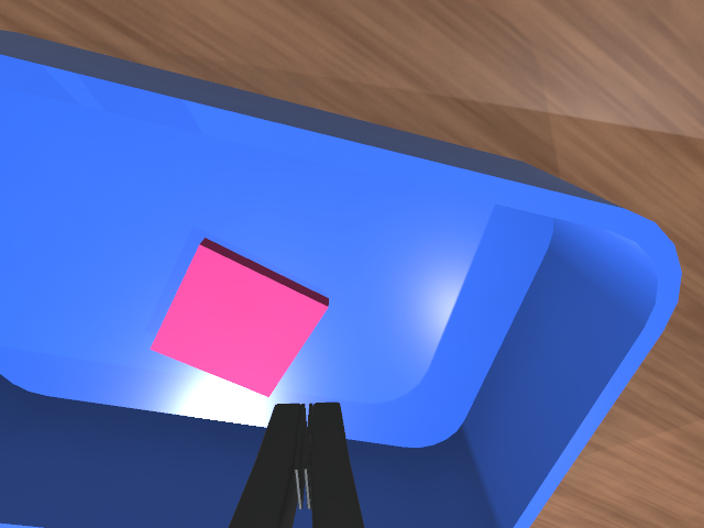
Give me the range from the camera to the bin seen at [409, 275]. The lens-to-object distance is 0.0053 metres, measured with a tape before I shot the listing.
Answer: Roughly 0.193 metres. The 0.0053 metres figure must have the wrong number or unit.
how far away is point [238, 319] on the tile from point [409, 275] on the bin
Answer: 0.085 metres.
